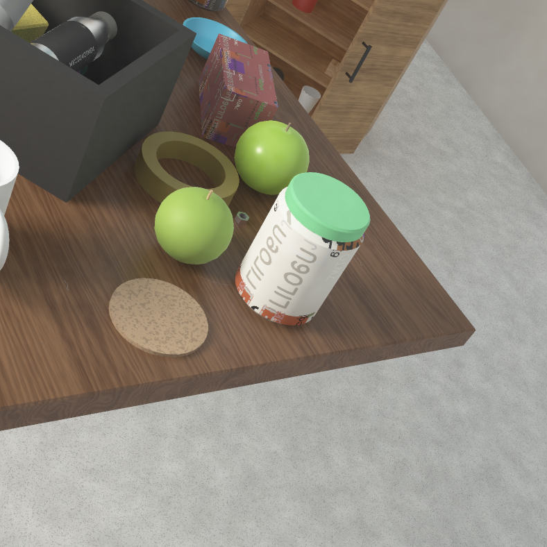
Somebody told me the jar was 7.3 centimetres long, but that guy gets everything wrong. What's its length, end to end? 14.3 centimetres
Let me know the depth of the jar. 77.5 centimetres
